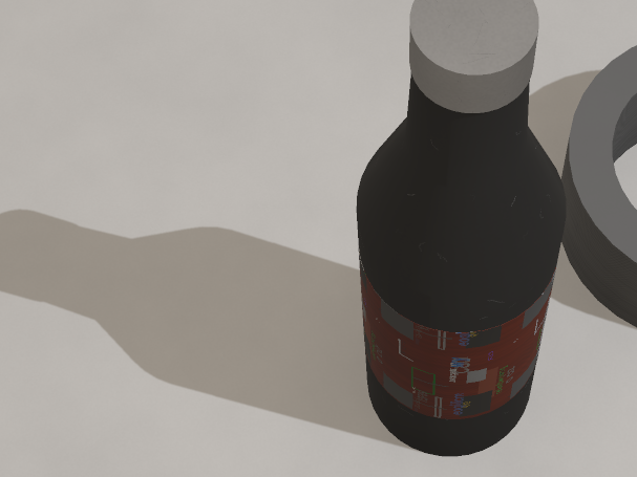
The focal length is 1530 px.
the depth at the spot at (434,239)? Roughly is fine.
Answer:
approximately 41 cm
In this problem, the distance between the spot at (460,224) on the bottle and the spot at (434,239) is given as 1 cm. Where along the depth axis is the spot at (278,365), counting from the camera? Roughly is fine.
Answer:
approximately 60 cm
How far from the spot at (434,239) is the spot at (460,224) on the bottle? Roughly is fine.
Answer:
1 cm
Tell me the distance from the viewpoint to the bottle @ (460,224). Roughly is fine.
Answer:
approximately 42 cm
